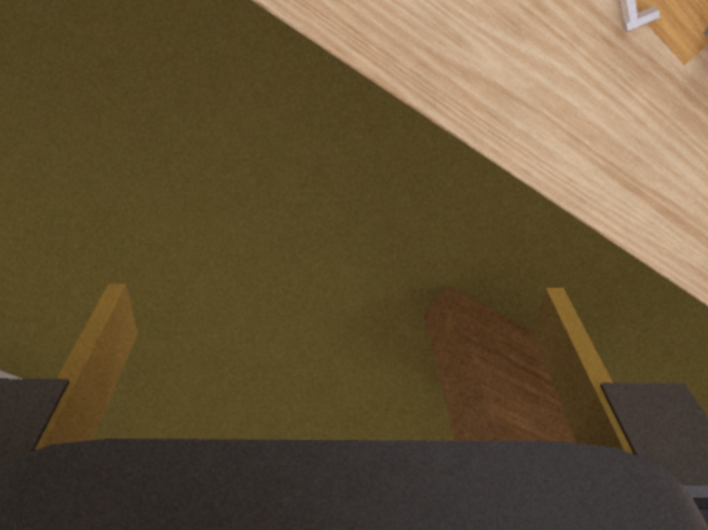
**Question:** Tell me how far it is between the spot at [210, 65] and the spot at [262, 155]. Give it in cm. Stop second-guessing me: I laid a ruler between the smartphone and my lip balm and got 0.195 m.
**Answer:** Approximately 21.9 centimetres.

